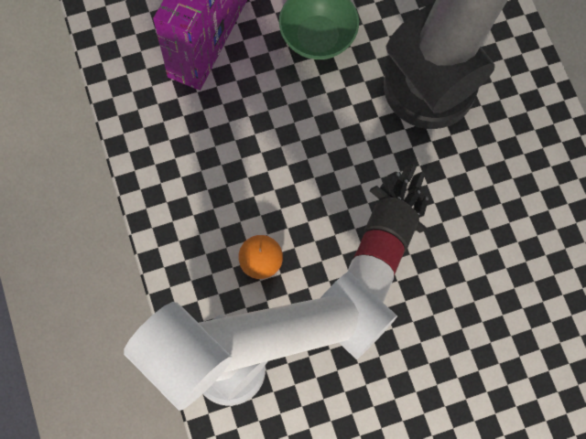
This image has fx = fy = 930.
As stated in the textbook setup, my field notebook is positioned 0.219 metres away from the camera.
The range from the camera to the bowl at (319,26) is 1.398 metres.
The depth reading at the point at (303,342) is 1.014 metres.
